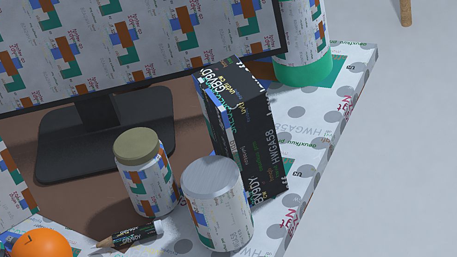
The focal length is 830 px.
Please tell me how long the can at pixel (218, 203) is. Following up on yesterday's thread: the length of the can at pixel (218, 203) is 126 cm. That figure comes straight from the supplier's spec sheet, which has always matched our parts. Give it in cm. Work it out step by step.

126 cm can't be right, so I'll go by the picture.
Depth ≈ 104.9 cm
Edge pixels: (202, 156), (234, 250)
Size in pixels = √((234 - 202)² + (250 - 156)²) = 99 px
True size = depth × size in pixels / focal length = 104.9 × 99 / 830 = 12.5 cm
